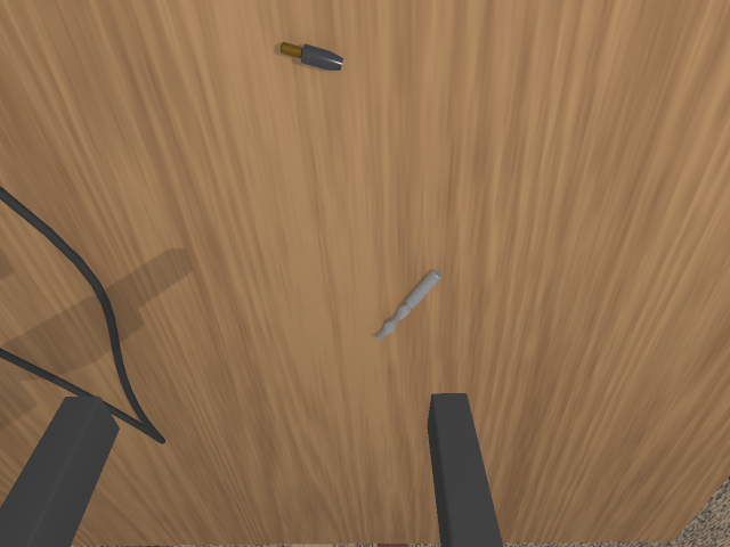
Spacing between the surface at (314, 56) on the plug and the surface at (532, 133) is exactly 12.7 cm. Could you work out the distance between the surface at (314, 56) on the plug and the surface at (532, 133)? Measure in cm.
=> 12.7 cm
